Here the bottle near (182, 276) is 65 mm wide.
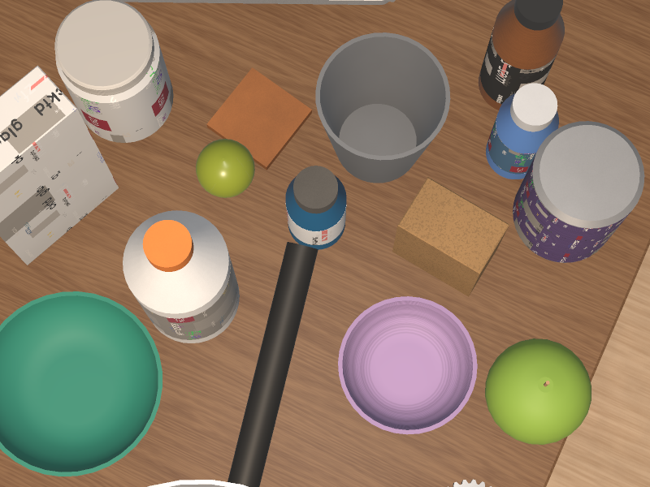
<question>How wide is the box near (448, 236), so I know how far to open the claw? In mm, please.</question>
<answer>65 mm</answer>
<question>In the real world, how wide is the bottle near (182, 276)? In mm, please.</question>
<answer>That's given as 65 mm.</answer>
